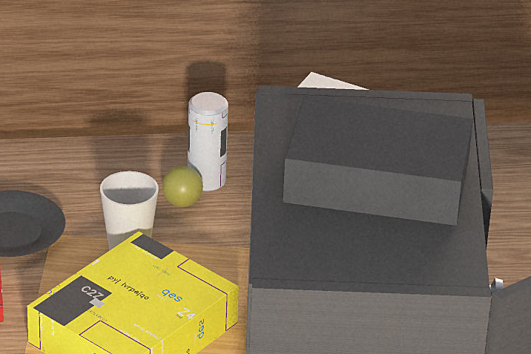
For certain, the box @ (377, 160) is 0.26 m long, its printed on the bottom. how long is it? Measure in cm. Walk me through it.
Physical span = 26.0 cm, as given
Answer: 26.0 cm
